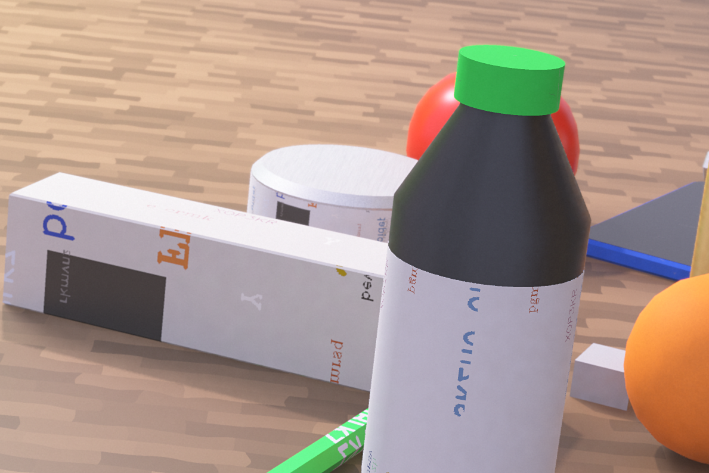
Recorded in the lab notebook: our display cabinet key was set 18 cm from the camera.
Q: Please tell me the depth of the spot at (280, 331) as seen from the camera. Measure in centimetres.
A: 71.2 cm.
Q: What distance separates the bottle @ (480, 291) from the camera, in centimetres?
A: 55.7 cm.
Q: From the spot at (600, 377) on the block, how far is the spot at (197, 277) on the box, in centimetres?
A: 14.8 cm.
